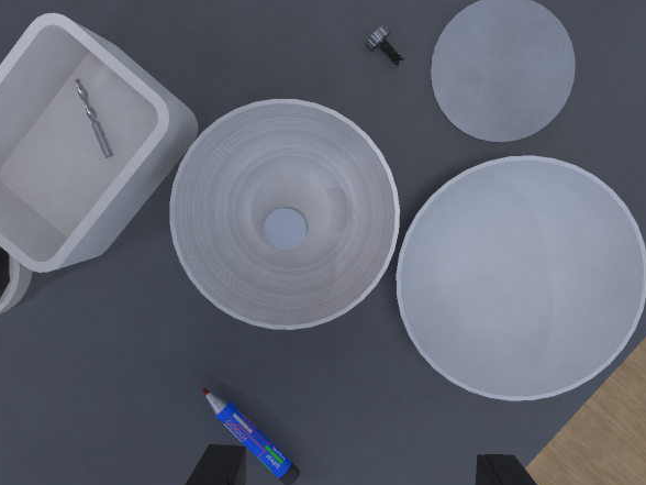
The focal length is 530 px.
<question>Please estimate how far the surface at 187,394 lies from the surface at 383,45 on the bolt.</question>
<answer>31 centimetres</answer>
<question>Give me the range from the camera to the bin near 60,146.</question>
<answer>41.2 centimetres</answer>
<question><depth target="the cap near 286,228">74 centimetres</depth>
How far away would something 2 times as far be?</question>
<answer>148 centimetres</answer>
